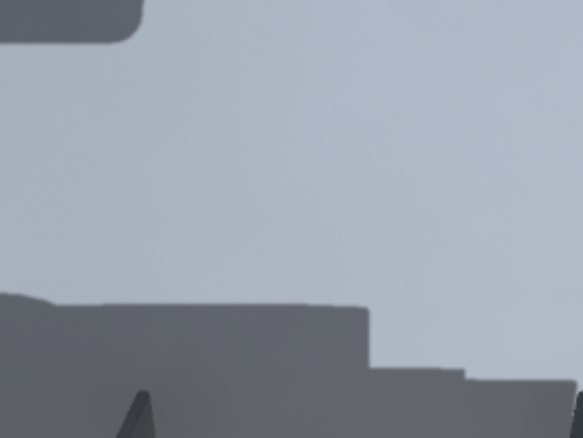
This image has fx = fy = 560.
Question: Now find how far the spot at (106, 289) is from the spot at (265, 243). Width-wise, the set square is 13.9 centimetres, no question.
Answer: 4.1 centimetres

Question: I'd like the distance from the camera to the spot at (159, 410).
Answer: 15 centimetres

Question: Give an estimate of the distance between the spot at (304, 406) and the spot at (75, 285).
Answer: 6.6 centimetres

